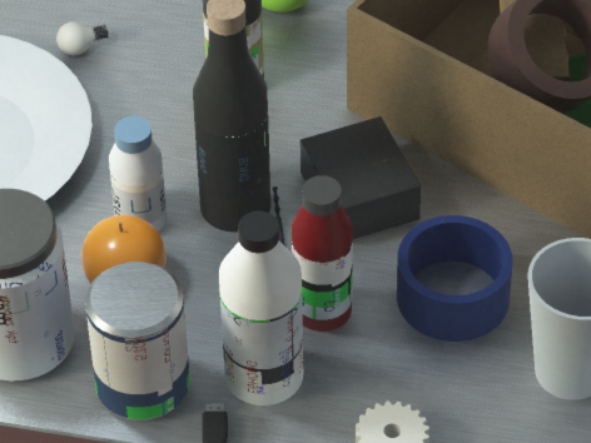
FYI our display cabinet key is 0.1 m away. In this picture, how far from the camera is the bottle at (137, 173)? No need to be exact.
Roughly 1.9 m from the viewpoint.
